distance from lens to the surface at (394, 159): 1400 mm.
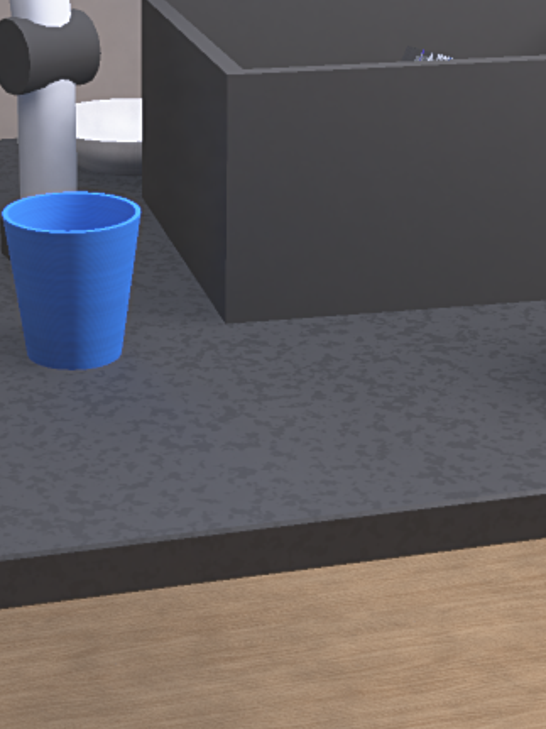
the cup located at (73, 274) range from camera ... 1278 mm.
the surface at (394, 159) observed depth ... 1400 mm.
